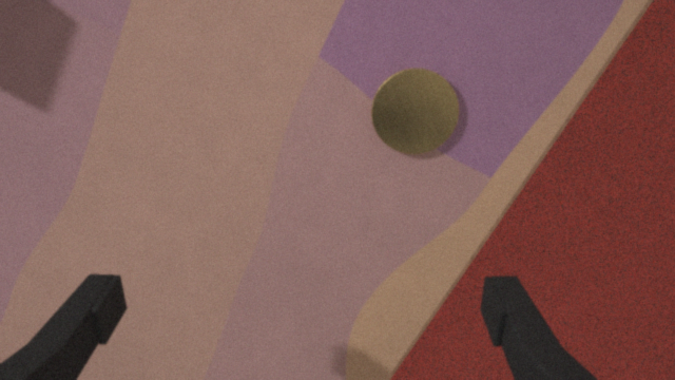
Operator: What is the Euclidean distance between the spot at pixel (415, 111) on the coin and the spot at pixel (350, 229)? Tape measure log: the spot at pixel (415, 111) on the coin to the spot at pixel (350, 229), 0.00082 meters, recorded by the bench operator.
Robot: I think there's been a mix-up: it looks like 0.042 meters, not 0.00082 meters.
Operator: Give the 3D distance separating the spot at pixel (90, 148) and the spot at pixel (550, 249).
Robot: 0.827 meters
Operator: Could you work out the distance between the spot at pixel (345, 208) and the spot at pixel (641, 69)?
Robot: 0.748 meters
